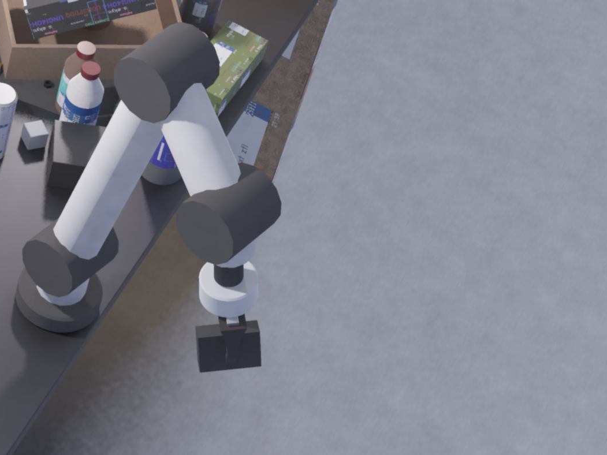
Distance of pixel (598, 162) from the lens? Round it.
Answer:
It's about 5.2 m away.
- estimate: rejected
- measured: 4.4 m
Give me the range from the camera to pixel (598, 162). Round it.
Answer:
The camera is 4.4 m from pixel (598, 162).
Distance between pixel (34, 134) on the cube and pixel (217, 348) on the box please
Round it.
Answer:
I get 0.5 m.
